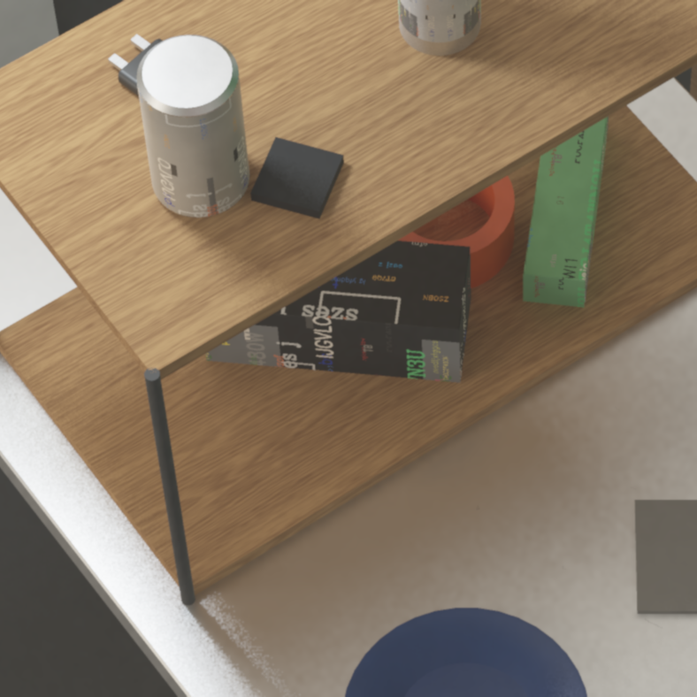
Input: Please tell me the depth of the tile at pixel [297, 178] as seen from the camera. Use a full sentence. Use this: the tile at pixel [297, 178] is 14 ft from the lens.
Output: The distance from the camera to the tile at pixel [297, 178] is 14 ft.
